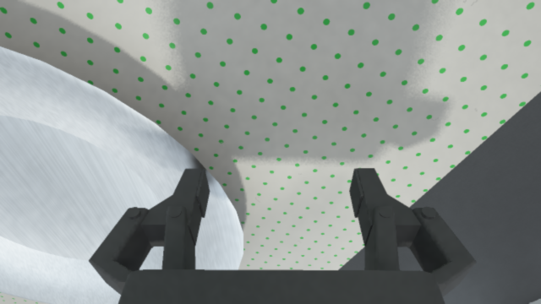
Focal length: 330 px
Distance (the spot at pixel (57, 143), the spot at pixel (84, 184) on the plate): 2.9 cm.
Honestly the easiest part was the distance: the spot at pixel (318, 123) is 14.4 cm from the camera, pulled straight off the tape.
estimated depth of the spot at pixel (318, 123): 14.4 cm.
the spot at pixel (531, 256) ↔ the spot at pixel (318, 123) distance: 232.7 cm.
